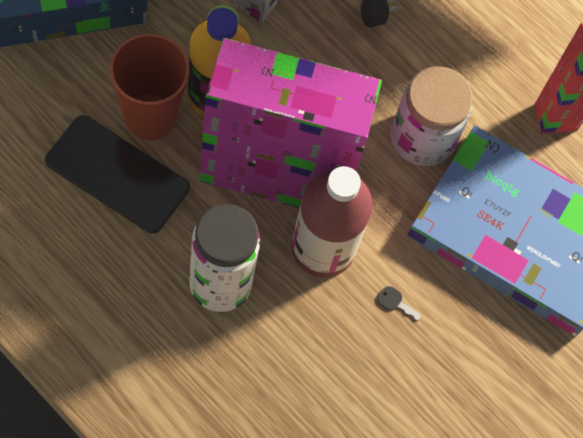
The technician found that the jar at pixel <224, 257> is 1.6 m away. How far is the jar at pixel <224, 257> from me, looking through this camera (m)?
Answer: 1.6
